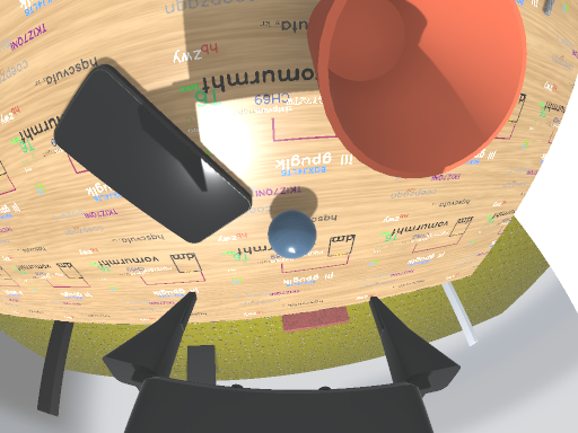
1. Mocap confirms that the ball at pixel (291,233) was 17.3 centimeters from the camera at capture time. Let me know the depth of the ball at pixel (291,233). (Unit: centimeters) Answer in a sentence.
The depth is 17.3 cm.
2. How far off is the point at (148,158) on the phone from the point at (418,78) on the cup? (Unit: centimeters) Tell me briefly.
Straight line: 15.3 cm.
